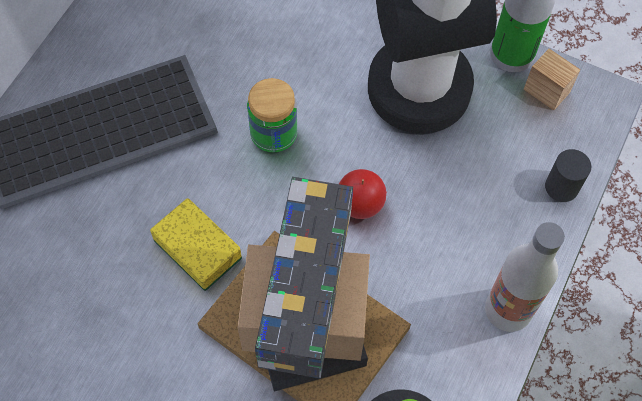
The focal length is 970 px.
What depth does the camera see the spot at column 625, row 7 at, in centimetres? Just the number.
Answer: 232.7
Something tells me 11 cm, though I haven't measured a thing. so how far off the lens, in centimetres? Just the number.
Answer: 232.7
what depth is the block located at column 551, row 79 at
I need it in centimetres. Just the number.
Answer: 129.4
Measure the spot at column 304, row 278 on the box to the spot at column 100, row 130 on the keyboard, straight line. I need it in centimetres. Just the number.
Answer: 44.3
